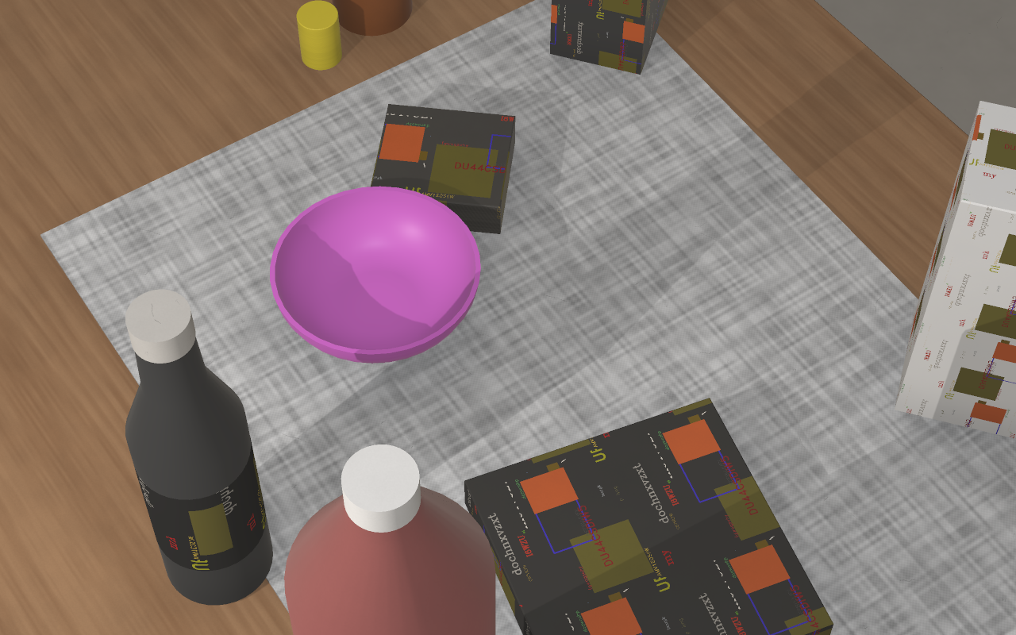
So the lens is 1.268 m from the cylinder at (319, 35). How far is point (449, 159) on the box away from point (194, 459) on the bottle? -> 0.346 m
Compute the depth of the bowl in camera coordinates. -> 1.185 m
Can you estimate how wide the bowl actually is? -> 0.128 m
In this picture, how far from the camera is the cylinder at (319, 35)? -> 1.268 m
